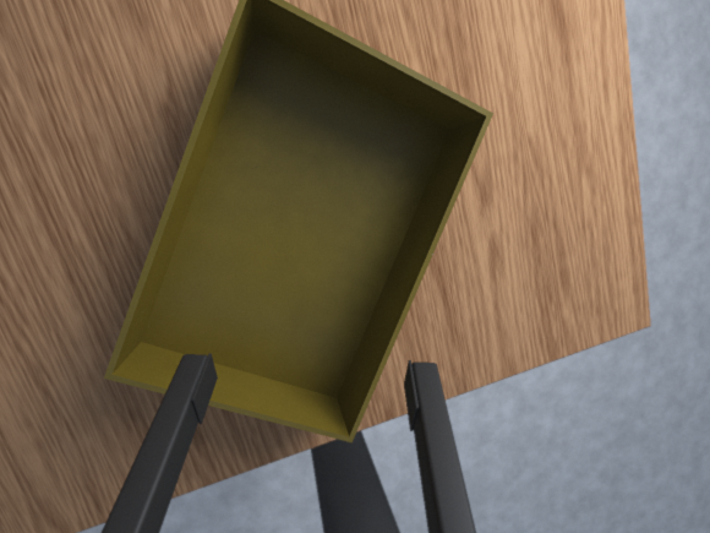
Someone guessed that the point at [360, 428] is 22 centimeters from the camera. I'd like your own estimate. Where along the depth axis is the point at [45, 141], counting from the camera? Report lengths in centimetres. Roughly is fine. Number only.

20

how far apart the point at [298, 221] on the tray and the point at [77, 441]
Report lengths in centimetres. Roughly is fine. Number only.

19

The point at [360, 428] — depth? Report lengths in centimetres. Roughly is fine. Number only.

27

